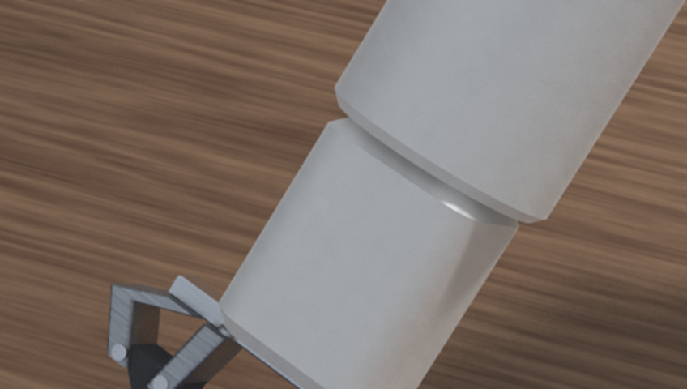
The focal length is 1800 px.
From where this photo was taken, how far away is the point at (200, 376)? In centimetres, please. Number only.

49

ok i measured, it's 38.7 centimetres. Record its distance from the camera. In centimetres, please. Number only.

38.7

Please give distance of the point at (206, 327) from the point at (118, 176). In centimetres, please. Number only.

19.7

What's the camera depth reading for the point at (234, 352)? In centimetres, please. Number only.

39

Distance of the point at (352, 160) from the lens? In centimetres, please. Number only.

35.4

